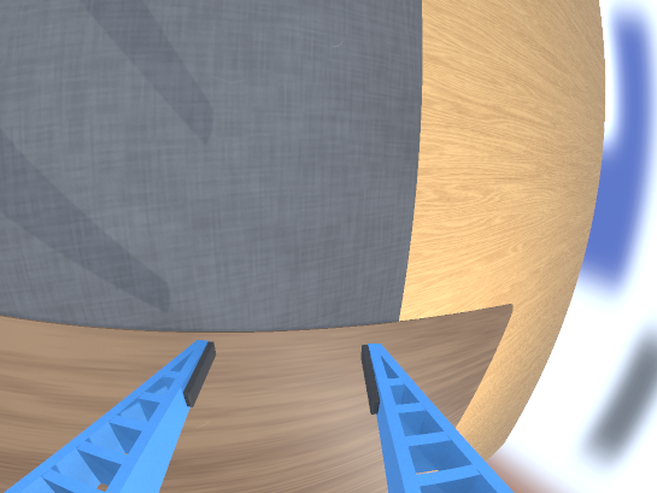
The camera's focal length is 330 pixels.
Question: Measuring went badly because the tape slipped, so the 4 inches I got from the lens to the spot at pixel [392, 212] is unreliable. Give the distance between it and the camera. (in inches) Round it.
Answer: 5 inches

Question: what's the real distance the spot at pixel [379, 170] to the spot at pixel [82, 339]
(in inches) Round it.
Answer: 5 inches

